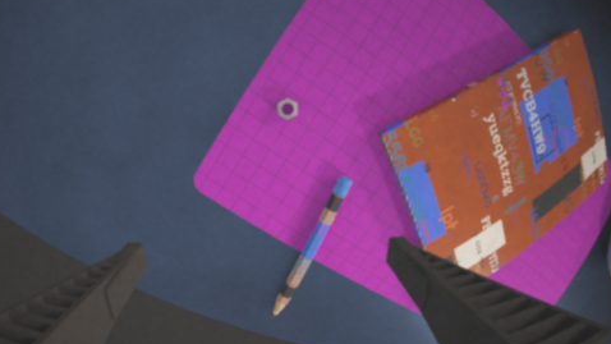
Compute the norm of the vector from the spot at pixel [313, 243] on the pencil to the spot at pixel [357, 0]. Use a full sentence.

Measured in 3D, the distance from the spot at pixel [313, 243] on the pencil to the spot at pixel [357, 0] is 18 cm.

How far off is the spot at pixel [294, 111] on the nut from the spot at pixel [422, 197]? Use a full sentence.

A string stretched from the spot at pixel [294, 111] on the nut to the spot at pixel [422, 197] would measure 11 cm.

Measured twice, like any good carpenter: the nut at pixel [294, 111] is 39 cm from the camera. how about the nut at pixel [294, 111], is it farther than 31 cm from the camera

yes

